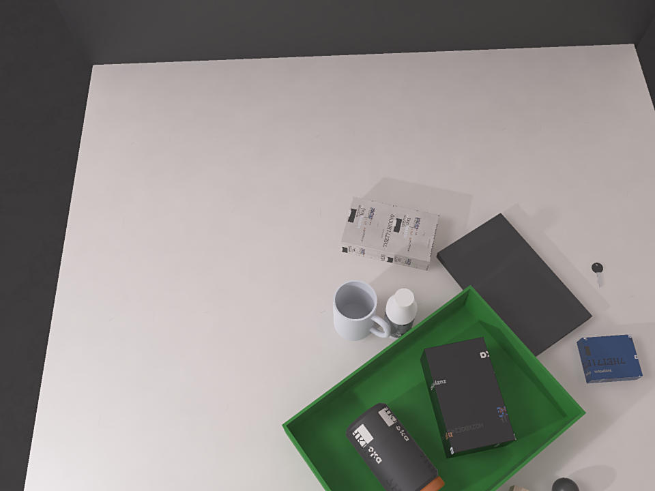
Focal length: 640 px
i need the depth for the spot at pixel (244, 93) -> It's 1329 millimetres away.
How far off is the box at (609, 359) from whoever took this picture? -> Roughly 1044 millimetres.
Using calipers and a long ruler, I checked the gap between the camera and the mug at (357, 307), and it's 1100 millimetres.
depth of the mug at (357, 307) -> 1100 millimetres.
